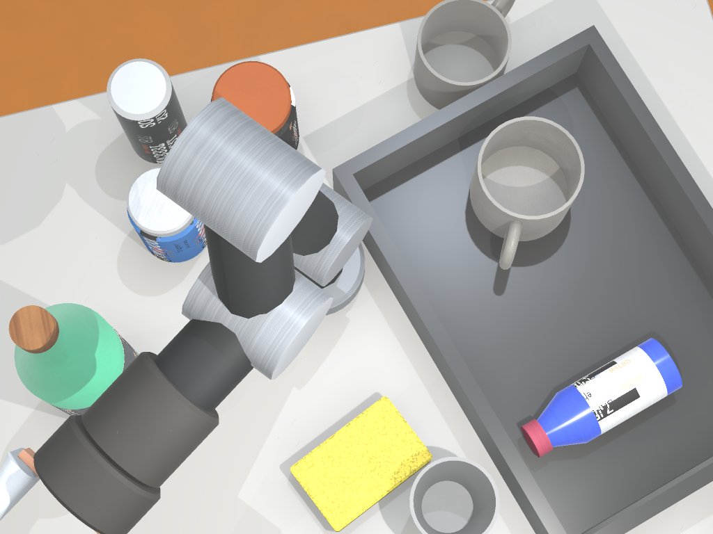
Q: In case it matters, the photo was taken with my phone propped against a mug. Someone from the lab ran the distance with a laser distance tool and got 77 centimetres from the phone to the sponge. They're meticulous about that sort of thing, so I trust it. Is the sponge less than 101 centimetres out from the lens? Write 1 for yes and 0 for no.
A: 1
